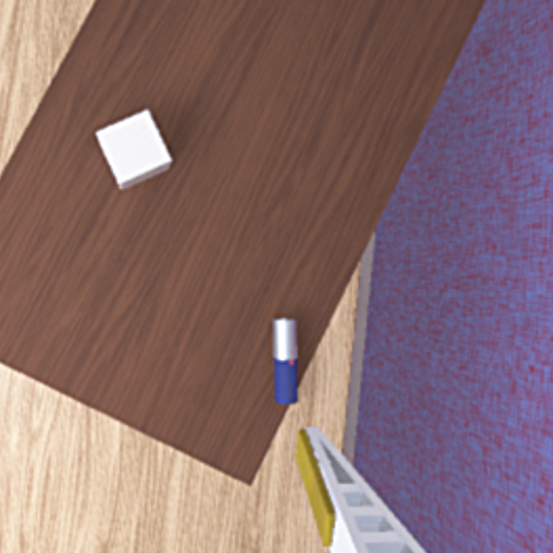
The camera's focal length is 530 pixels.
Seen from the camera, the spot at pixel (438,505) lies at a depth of 894mm.
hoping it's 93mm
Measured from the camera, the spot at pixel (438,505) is 894mm away.
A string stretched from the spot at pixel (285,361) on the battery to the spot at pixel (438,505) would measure 588mm.
